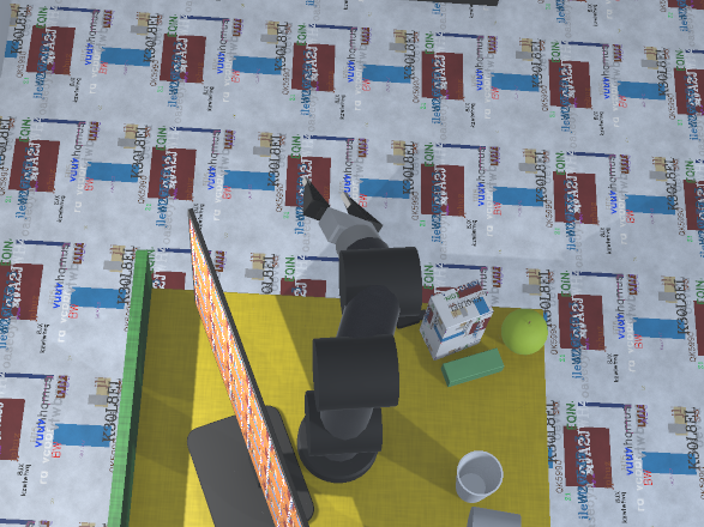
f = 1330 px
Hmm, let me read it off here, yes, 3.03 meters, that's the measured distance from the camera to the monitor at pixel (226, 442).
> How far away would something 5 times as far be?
15.15 meters.
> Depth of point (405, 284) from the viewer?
2.68 meters.
